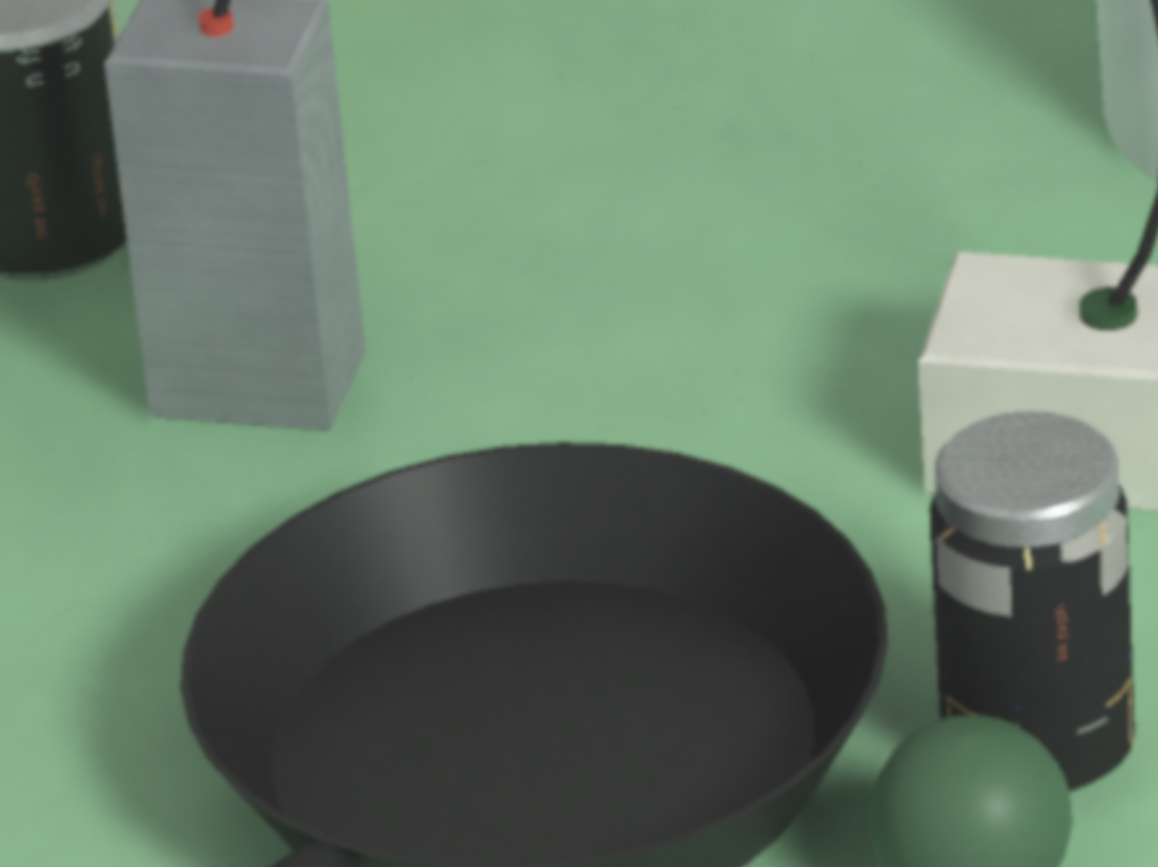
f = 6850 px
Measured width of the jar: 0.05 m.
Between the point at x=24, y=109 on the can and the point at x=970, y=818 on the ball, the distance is 0.42 m.
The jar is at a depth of 1.75 m.
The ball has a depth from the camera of 1.72 m.
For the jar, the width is 0.05 m.
